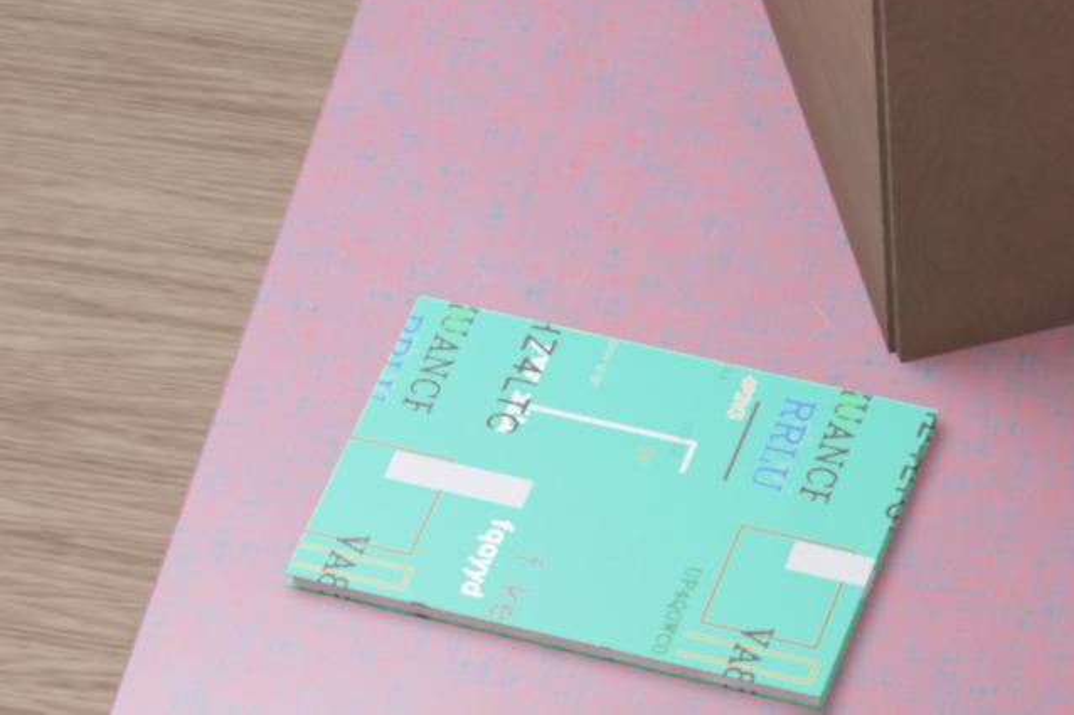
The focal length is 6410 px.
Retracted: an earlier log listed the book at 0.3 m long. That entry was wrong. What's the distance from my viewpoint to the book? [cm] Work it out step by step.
Actual size ~ 24.2 cm
Opposite edges: (352, 438), (880, 561)
Apparent size = sqrt((880 - 352)**2 + (561 - 438)**2) = 542 px
Depth = focal length * actual size / apparent size = 6410 * 24.2 / 542 = 286.2 cm
